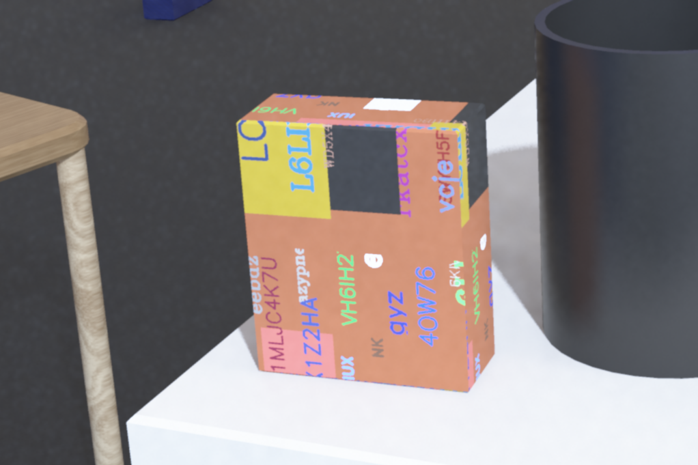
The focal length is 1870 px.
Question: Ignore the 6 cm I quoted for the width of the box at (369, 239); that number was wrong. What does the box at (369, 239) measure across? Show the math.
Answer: Distance: about 55.1 cm
Edge pixels: (248, 248), (489, 238)
Apparent size = sqrt((489 - 248)^2 + (248 - 238)^2) = 241 px
Real size = distance * apparent size / focal length = 55.1 * 241 / 1870 = 7.1 cm
